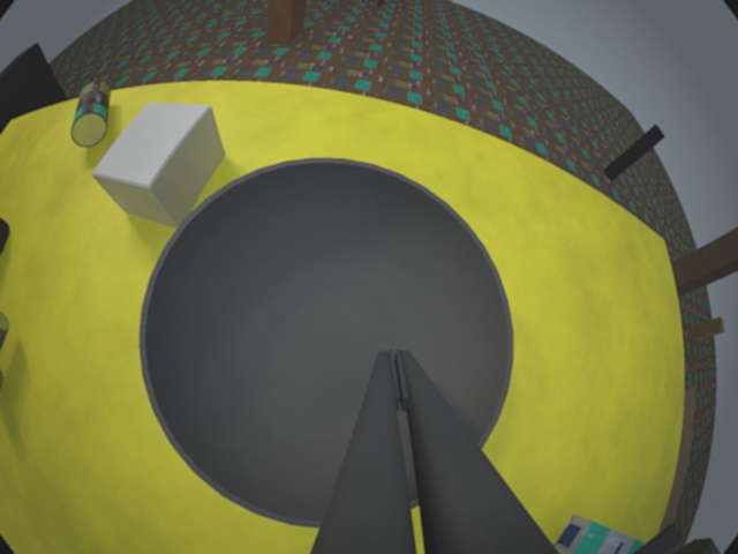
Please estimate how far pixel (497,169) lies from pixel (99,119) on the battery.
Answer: ~305 mm
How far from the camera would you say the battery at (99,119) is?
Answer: ~114 mm
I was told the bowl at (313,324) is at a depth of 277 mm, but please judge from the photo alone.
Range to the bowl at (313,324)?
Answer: ~117 mm
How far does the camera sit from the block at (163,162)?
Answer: ~91 mm
